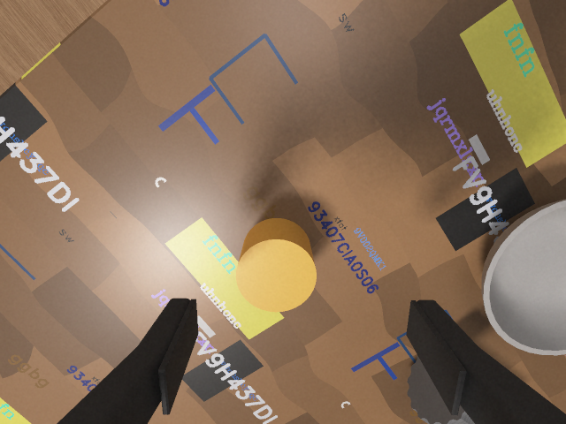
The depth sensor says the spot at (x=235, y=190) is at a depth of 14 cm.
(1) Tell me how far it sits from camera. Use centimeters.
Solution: 14 cm.
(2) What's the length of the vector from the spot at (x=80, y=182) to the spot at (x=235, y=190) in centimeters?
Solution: Roughly 6.3 cm.
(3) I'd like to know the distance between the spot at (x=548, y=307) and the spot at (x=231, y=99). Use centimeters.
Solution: Roughly 16.1 cm.
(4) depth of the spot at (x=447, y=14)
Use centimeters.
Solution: Roughly 12.2 cm.
